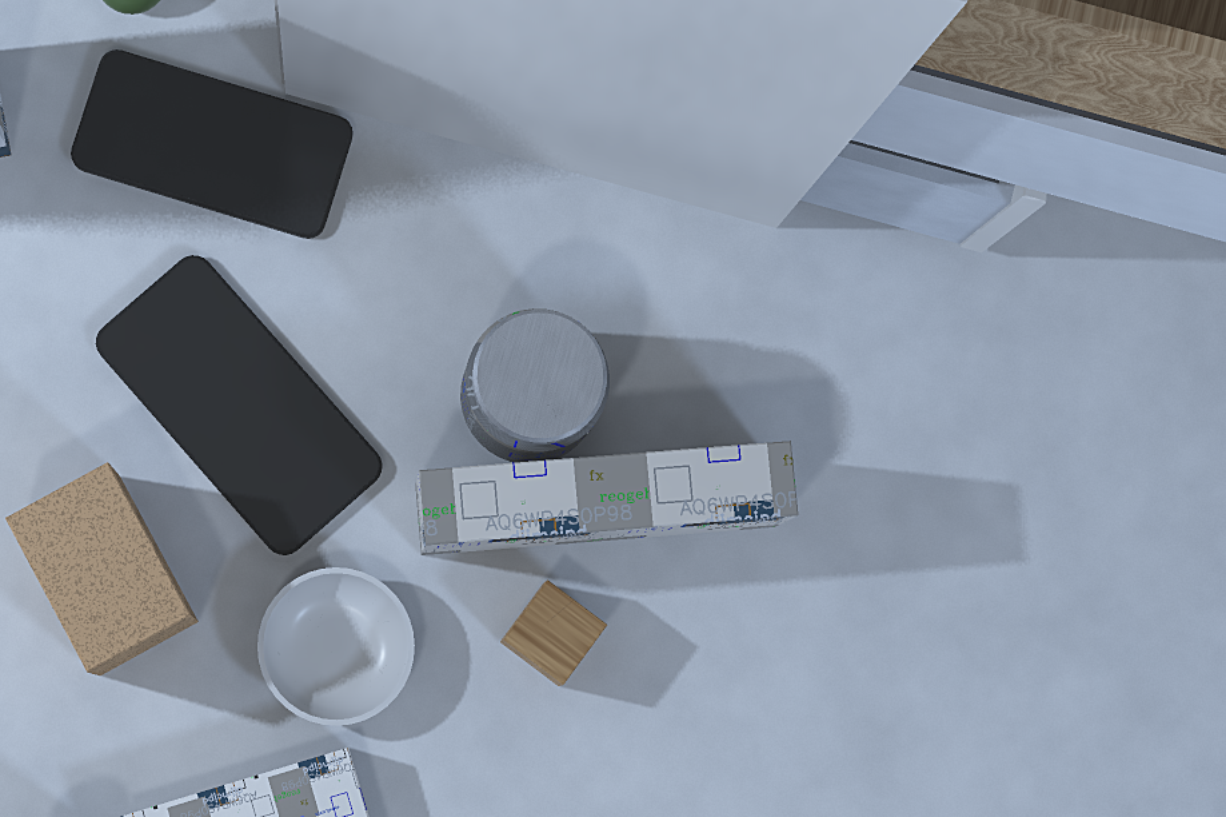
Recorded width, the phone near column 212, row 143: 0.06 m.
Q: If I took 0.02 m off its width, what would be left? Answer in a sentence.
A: That would be 0.04 m.
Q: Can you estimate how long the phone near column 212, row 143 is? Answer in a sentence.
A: It's 0.13 m long.
